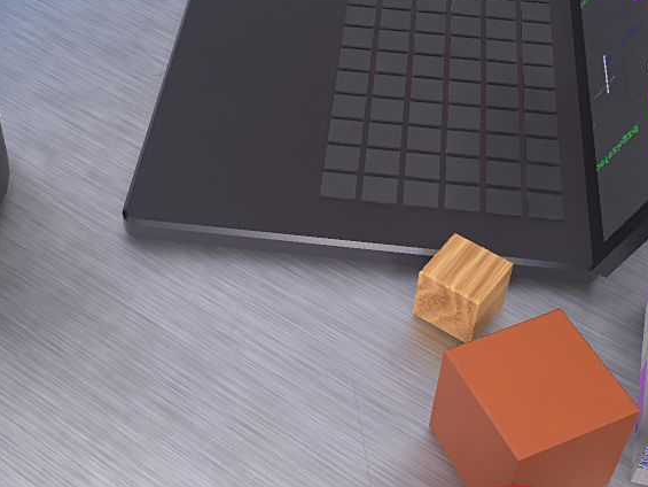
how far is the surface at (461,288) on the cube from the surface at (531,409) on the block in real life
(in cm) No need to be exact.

8cm

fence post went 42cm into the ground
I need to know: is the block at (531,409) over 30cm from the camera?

yes

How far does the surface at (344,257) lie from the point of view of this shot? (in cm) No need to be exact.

50cm

